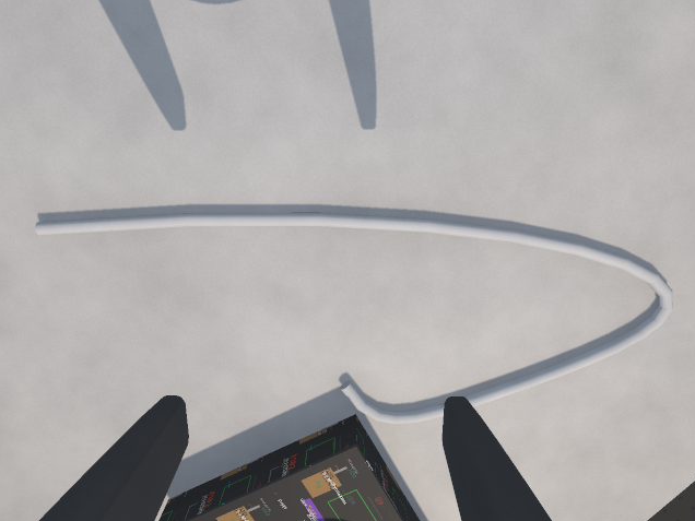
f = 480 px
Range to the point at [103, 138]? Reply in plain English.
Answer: It's about 0.222 meters away.
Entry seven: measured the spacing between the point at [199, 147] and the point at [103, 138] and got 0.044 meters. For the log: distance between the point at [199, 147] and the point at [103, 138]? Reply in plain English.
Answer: It comes to 0.044 meters.
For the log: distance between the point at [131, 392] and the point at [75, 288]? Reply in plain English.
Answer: I get 0.063 meters.
